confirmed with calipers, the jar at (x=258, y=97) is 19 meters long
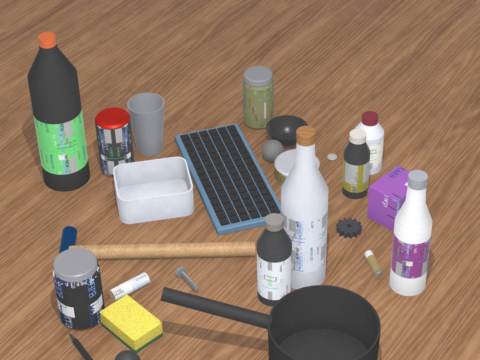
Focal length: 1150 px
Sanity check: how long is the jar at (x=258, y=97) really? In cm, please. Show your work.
19 meters can't be right, so I'll go by the picture.
Distance from the camera: about 225.7 cm
Endpoints: (257, 65), (258, 128)
Apparent size = sqrt((258 - 257)^2 + (128 - 65)^2) = 63 px
Physical size = distance from the camera * apparent size / focal length = 225.7 * 63 / 1150 = 12.4 cm
